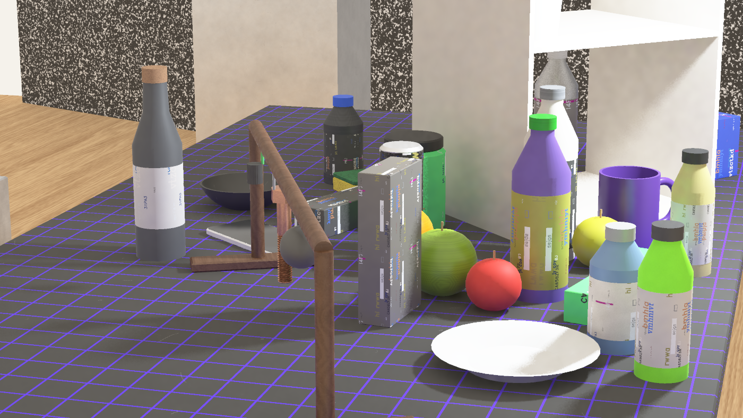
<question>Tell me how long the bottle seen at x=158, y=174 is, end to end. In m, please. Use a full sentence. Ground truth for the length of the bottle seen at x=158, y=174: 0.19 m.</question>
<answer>The true length of the bottle seen at x=158, y=174, not its pixel size, is 0.19 m.</answer>
